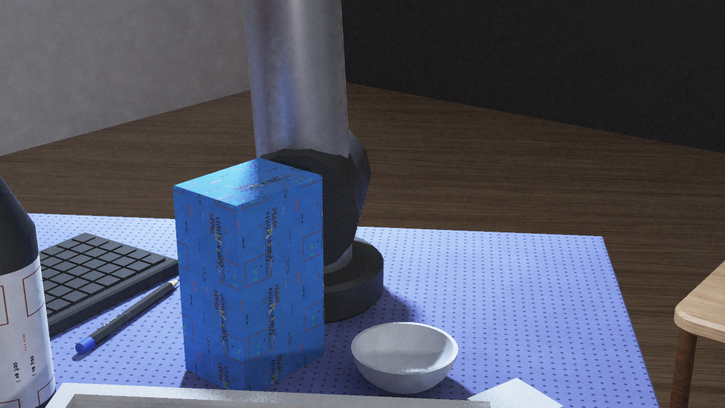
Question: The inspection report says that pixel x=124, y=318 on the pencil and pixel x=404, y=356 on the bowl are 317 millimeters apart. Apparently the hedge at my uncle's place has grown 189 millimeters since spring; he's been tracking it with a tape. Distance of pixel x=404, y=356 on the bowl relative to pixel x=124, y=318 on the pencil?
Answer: 317 millimeters

